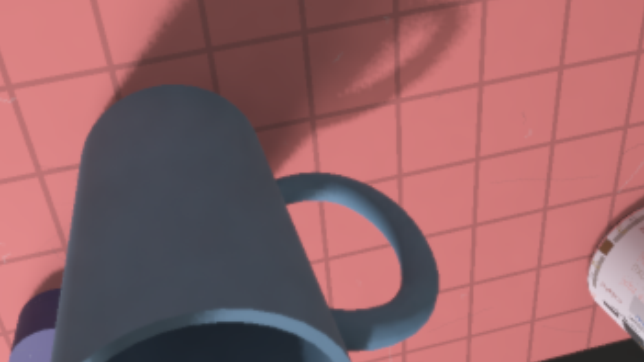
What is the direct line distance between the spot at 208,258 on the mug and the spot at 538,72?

Roughly 17.2 centimetres

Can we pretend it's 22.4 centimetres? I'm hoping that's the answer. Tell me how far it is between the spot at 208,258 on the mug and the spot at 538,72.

Roughly 17.2 centimetres

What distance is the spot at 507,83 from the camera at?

Roughly 24.6 centimetres

